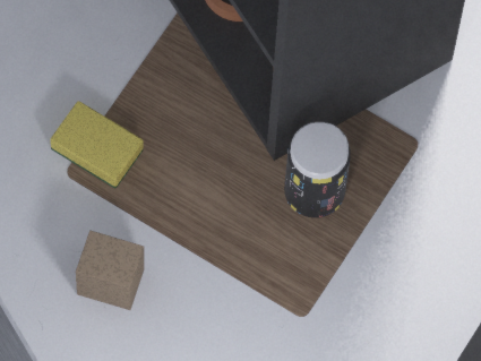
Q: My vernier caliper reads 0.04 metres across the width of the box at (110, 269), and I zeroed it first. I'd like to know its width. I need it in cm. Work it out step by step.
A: Actual size ≈ 4.0 cm, as given
Answer: 4.0 cm
